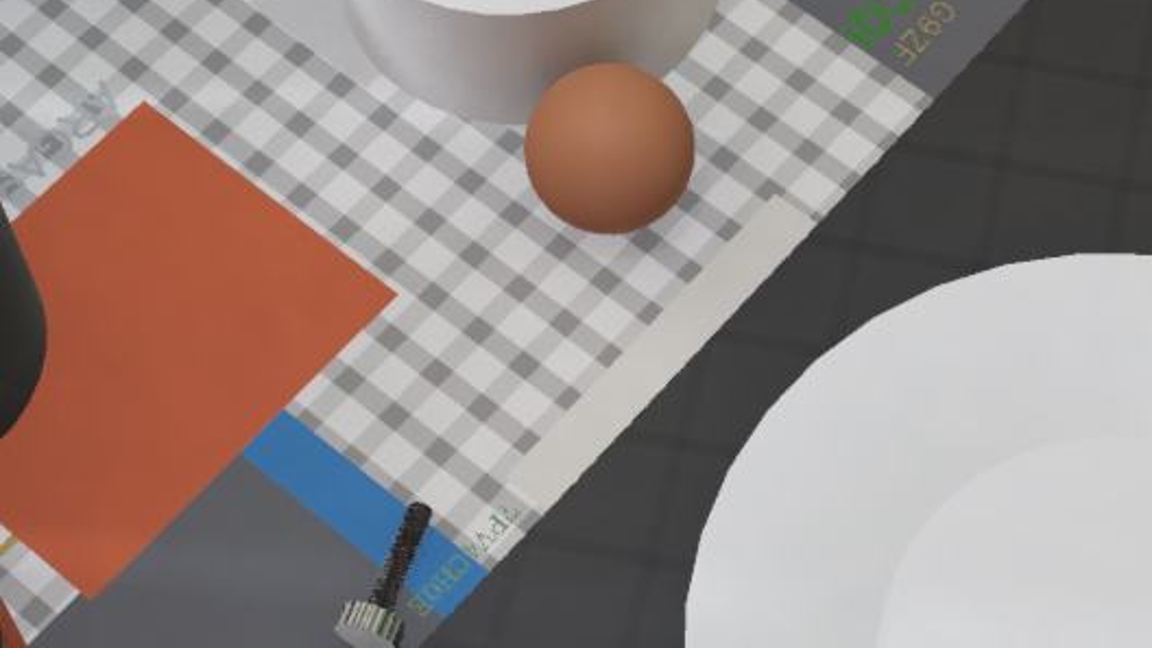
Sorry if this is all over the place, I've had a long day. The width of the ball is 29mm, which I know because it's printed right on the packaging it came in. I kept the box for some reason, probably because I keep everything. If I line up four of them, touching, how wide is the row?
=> That would be 116mm.
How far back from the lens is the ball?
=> 546mm.
